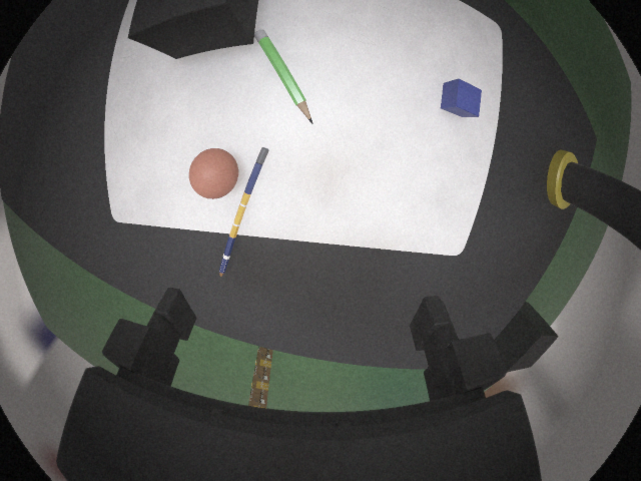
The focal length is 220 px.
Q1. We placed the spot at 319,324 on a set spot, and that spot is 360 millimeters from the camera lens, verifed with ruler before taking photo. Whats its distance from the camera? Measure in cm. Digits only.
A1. 36

